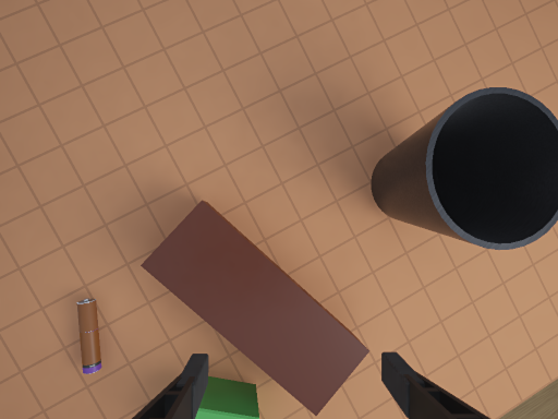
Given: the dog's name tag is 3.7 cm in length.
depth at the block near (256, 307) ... 19.1 cm
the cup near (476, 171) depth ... 20.7 cm
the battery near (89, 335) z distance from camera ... 20.2 cm
